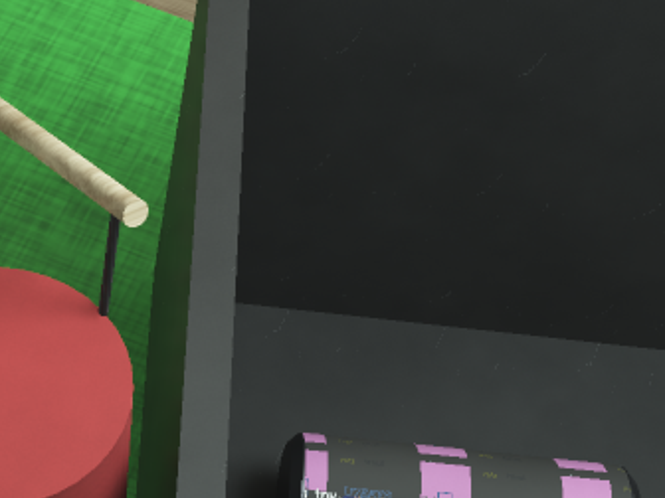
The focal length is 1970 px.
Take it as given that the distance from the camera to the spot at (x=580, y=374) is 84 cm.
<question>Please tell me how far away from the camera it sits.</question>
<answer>84 cm</answer>
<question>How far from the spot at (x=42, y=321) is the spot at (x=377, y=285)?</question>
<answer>~30 cm</answer>
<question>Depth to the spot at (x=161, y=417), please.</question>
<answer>~63.9 cm</answer>
